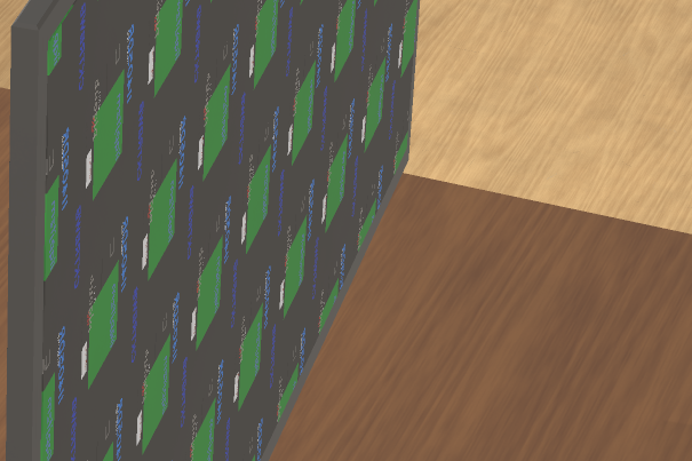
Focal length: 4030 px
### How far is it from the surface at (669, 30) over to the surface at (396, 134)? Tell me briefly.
Around 1.84 metres.

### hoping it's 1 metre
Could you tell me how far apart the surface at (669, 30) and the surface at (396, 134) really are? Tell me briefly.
Roughly 1.84 metres.

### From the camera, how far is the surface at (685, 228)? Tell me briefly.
3.25 metres.

